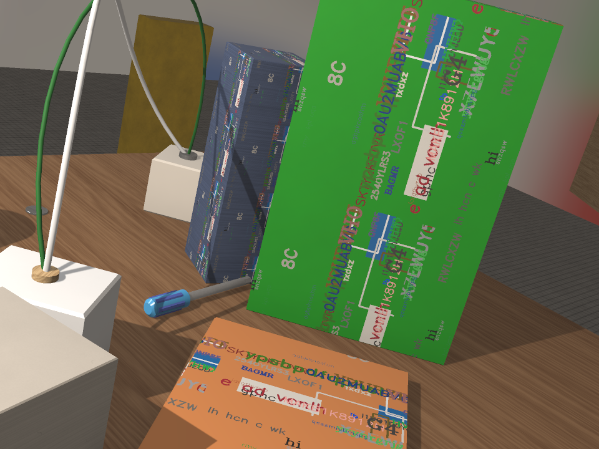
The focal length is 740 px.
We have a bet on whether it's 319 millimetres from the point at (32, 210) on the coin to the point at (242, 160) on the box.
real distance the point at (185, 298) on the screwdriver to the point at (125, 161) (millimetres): 395
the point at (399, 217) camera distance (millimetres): 635
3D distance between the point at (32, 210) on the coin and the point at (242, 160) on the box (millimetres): 248
